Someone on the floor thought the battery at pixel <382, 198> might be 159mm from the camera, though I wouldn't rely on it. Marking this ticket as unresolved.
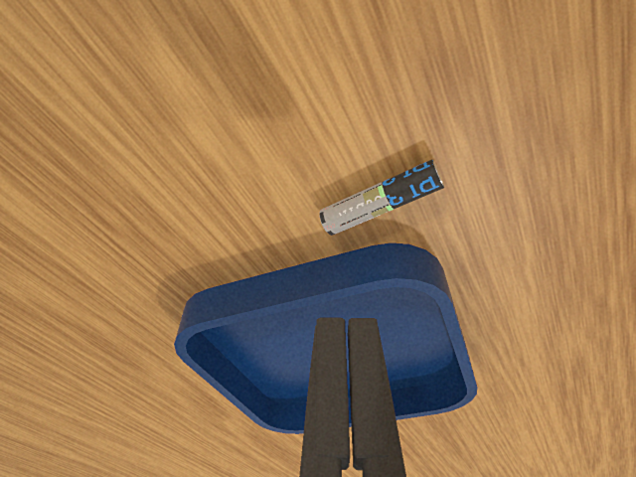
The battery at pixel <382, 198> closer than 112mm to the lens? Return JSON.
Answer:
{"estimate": false}
